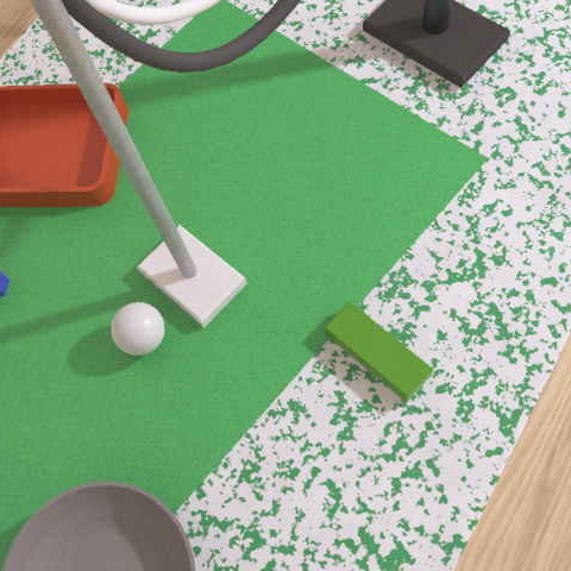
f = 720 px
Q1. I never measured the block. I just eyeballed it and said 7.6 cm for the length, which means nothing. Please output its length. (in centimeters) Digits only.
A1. 8.4

